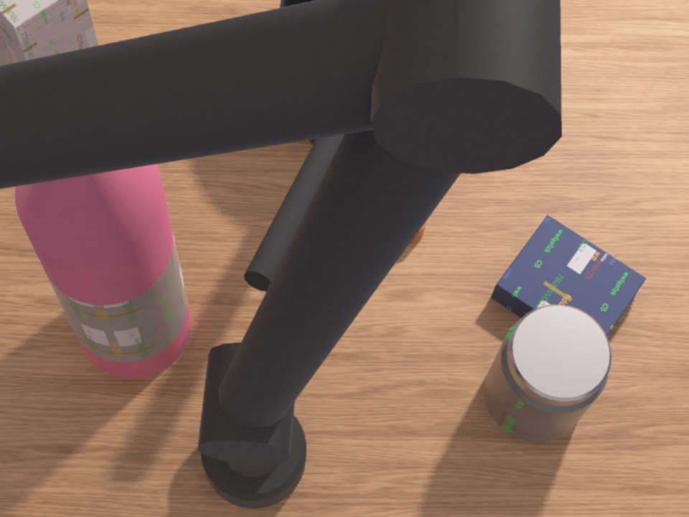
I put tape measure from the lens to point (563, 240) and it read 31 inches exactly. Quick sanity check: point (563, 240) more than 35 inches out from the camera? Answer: no
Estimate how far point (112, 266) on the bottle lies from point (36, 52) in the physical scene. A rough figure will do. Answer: 8 inches
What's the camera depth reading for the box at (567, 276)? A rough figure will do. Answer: 31 inches
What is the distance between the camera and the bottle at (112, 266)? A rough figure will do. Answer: 24 inches
